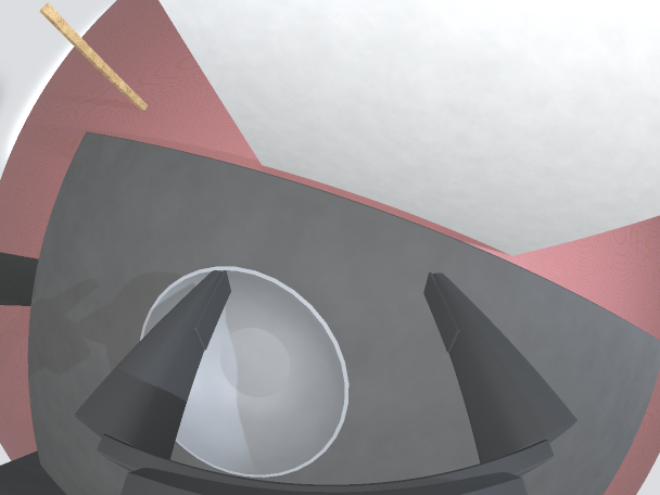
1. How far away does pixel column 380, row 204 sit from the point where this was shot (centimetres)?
~114 centimeters.
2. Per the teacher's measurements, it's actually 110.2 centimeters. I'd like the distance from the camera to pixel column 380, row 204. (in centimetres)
110.2 centimeters.
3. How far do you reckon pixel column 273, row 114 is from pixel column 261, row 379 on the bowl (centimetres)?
~70 centimeters.
